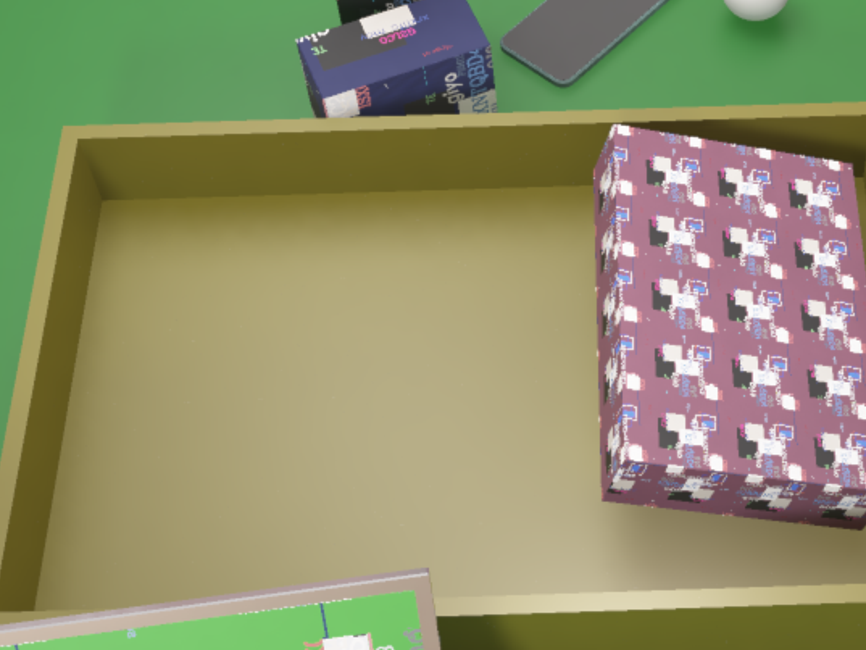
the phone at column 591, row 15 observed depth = 1.49 metres
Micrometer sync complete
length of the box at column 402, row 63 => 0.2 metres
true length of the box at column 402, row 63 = 0.2 metres
